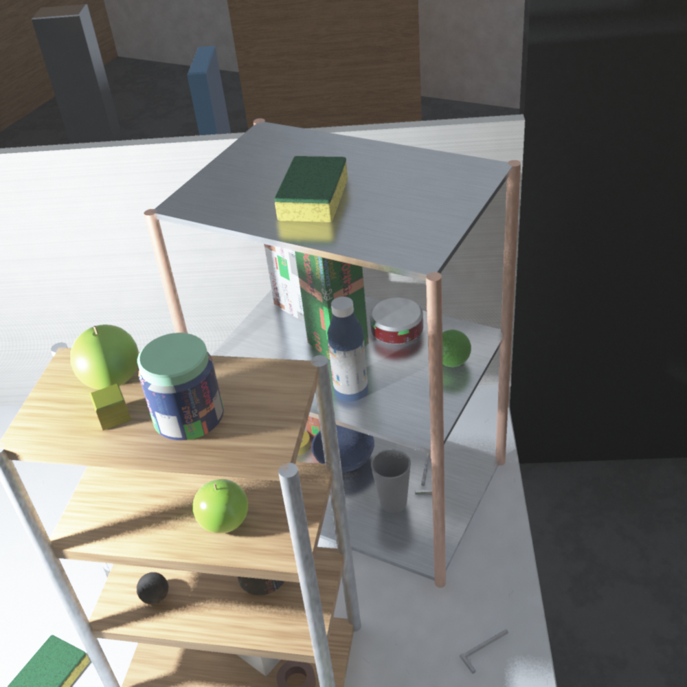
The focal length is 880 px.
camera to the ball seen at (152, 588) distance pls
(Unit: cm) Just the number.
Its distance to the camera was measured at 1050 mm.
105
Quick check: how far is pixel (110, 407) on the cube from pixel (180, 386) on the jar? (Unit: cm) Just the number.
9.4
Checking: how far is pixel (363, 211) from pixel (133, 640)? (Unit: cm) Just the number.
57.7
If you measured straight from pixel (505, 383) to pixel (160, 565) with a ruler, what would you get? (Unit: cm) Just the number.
60
